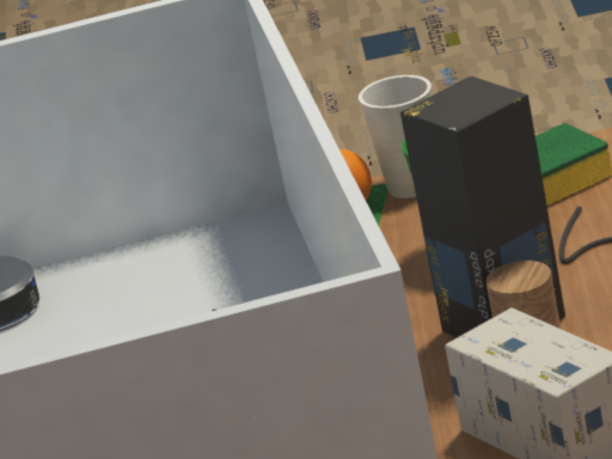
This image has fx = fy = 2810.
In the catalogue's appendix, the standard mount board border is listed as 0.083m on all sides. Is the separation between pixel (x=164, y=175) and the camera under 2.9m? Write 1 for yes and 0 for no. 1
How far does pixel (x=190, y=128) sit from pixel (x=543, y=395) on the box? roughly 0.6m
